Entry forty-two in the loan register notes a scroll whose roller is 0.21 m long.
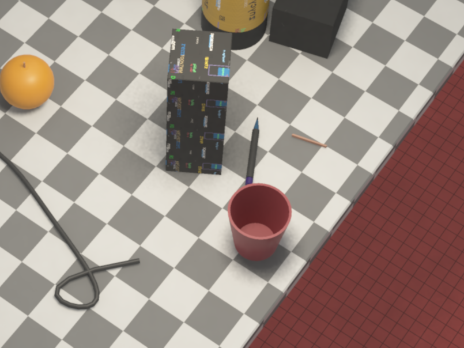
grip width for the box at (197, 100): 0.07 m.
